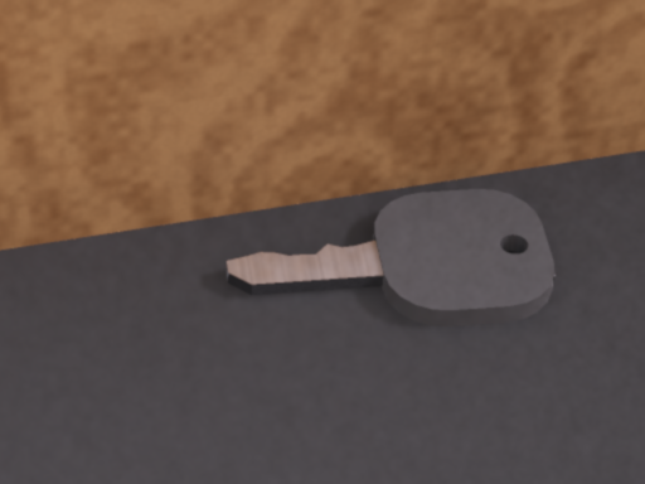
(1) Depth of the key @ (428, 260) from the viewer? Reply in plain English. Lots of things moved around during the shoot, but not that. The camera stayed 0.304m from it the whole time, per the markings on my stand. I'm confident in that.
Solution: It's 0.304m.
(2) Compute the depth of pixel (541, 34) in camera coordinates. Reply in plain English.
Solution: Depth: 0.306m.
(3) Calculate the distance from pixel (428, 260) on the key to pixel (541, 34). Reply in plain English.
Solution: I get 0.035m.
